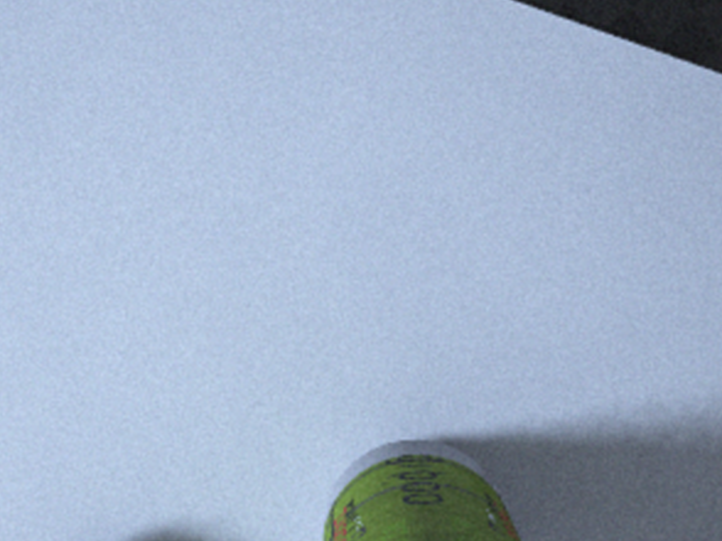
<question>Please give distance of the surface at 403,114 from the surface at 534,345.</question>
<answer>~9 cm</answer>
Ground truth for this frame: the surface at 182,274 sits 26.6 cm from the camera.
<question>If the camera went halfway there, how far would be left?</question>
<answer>13.3 cm</answer>
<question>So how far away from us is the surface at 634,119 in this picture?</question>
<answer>~26.3 cm</answer>
